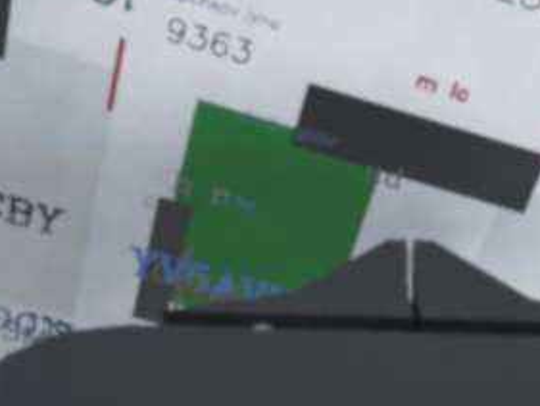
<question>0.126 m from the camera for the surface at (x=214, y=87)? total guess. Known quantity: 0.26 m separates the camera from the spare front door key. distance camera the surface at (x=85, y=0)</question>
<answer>about 0.167 m</answer>
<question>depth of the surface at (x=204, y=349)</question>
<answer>about 0.086 m</answer>
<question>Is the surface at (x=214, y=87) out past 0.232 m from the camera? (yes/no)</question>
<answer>no</answer>
